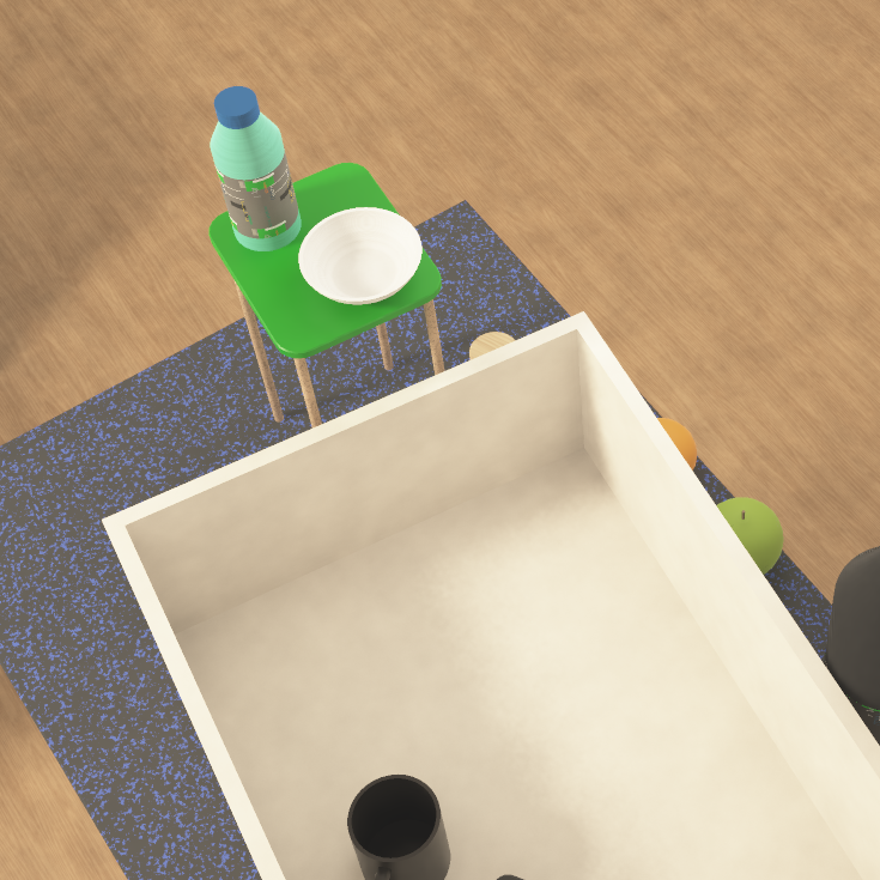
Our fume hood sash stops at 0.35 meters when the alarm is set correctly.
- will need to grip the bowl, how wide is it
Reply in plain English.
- Around 0.09 meters across.
